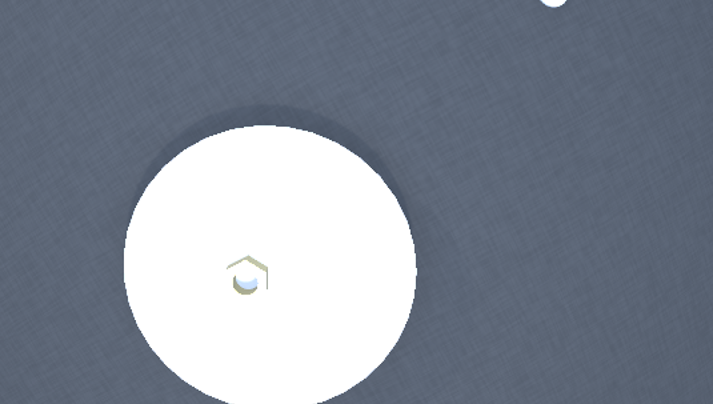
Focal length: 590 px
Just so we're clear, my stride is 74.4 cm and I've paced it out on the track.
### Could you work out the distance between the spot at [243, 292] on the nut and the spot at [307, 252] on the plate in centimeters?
Close to 4.8 cm.

